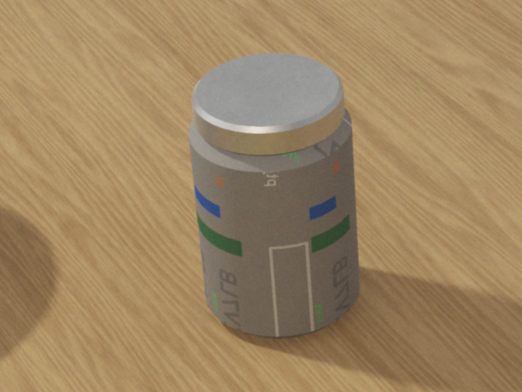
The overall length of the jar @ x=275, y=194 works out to 13 centimeters.
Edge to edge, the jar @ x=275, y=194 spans 7.2 centimeters.
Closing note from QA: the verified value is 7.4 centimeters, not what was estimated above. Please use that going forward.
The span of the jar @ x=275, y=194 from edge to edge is 7.4 centimeters.
